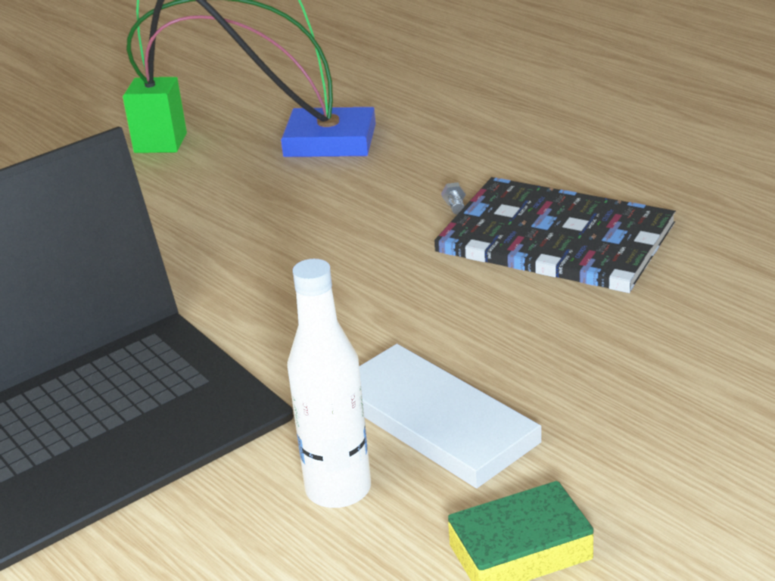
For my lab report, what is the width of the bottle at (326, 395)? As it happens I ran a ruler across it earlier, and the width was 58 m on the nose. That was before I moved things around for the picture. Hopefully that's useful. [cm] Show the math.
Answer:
58 m can't be right, so I'll go by the picture.
Depth ≈ 111.4 cm
Opposite edges: (291, 387), (360, 378)
Apparent size = √((360 − 291)² + (387 − 378)²) = 70 px
Focal length ≈ 1330 px
Physical size = depth × apparent size / focal length = 111.4 × 70 / 1330 = 5.9 cm
